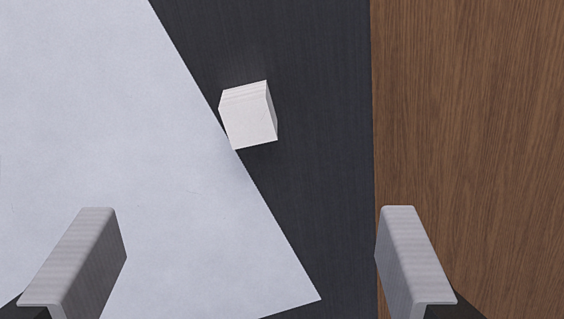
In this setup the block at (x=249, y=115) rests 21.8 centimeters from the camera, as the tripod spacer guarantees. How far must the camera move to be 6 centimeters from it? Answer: 15.8 centimeters.
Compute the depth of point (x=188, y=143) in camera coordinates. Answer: 25.5 centimeters.
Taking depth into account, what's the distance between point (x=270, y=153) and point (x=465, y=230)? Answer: 132.2 centimeters.
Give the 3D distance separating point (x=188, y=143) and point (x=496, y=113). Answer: 113.3 centimeters.
